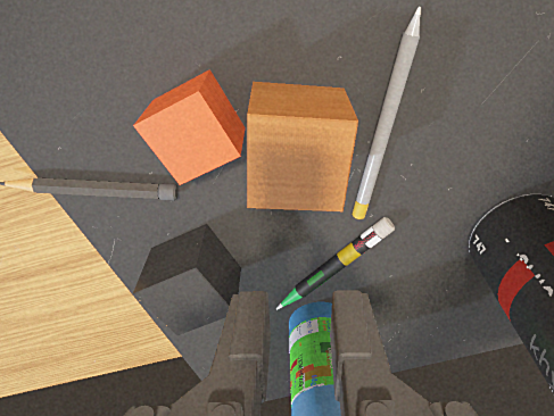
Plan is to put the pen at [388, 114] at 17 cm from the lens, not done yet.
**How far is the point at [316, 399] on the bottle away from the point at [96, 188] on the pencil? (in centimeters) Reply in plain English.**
Measured in 3D, the distance from the point at [316, 399] on the bottle to the point at [96, 188] on the pencil is 17.7 cm.

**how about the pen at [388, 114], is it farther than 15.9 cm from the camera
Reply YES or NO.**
YES

